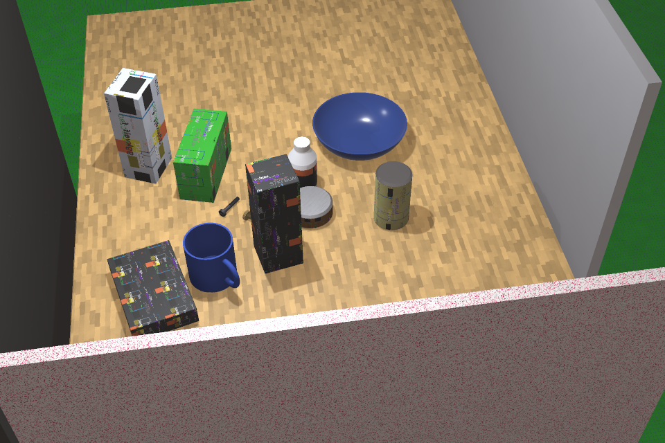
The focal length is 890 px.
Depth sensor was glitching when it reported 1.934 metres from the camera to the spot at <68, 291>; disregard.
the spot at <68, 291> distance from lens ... 2.298 metres.
